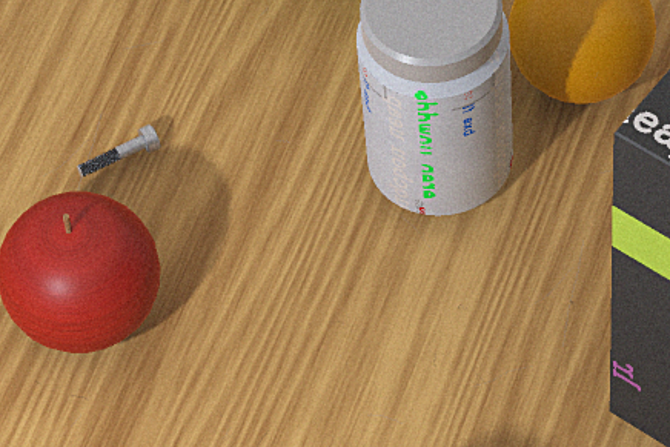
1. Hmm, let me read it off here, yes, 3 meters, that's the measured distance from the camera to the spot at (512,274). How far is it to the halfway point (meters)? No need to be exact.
1.5 meters.
